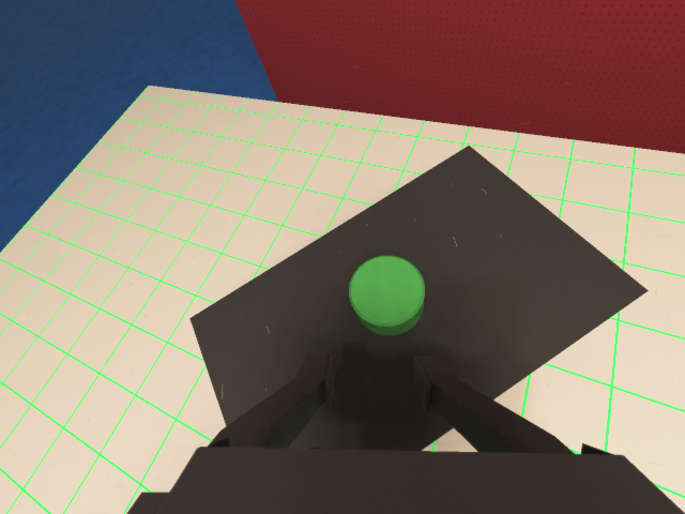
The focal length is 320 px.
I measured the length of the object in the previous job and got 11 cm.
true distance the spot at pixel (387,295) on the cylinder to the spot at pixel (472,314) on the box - 5.1 cm
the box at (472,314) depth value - 18.2 cm
